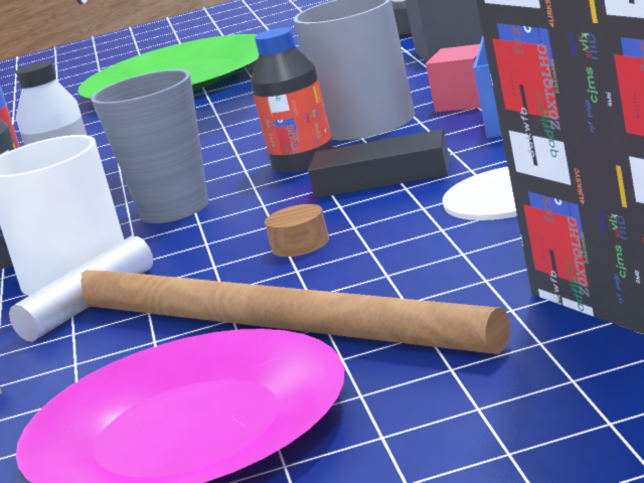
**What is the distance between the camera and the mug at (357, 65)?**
118 cm

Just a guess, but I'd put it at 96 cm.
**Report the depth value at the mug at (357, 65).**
118 cm

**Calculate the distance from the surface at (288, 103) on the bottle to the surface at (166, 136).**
11 cm

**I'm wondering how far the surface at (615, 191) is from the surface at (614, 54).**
8 cm

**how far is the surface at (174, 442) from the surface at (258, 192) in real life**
40 cm

